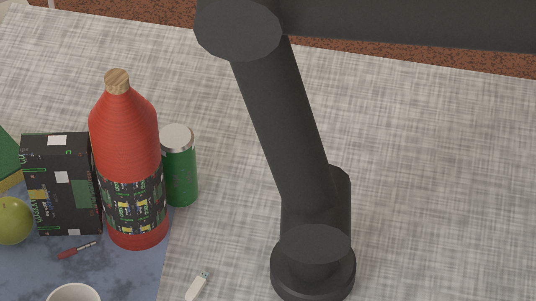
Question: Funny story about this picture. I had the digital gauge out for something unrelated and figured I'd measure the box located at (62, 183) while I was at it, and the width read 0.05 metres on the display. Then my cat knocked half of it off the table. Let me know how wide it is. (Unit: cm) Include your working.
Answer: Physical size = 5.0 cm (from the question)
Answer: 5.0 cm
